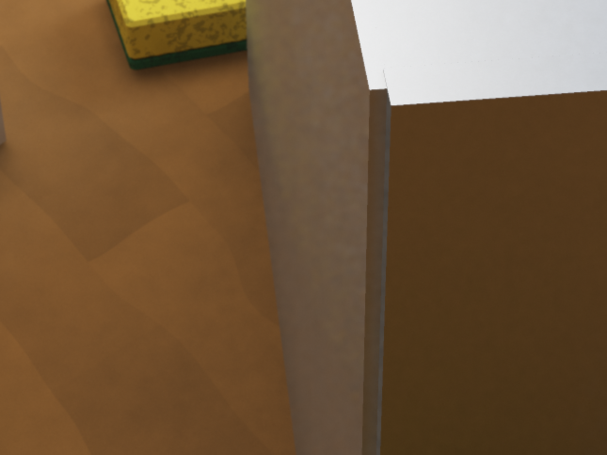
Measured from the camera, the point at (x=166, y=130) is 874mm away.
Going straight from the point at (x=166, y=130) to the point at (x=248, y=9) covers 76mm.
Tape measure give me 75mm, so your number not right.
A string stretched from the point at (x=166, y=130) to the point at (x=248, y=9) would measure 75mm.
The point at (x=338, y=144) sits 449mm from the camera.
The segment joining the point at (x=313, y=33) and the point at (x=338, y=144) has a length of 56mm.
